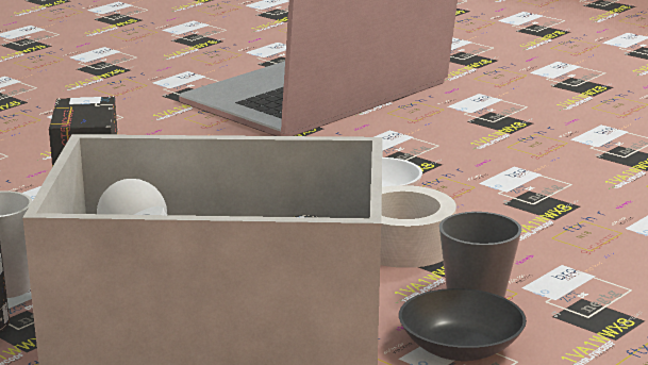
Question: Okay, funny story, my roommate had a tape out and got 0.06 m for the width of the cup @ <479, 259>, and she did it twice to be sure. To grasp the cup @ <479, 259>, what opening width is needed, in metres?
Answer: 0.06 m

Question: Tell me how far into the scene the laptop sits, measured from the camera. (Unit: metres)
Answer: about 1.52 m

